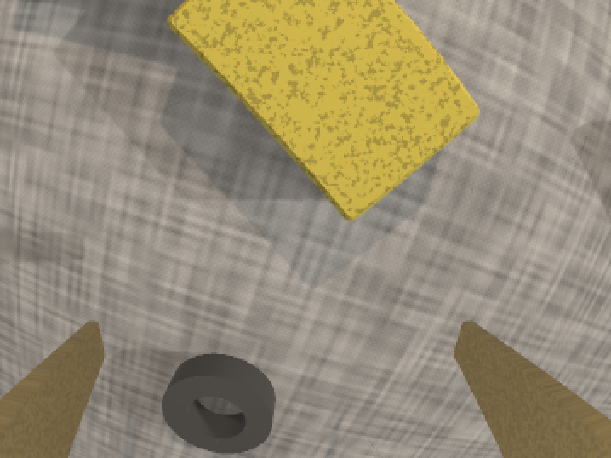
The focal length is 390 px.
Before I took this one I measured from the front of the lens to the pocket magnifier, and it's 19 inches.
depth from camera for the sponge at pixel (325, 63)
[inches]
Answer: 4.7
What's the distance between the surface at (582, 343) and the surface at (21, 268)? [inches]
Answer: 13.3
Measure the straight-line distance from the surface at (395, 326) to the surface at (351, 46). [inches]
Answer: 5.1
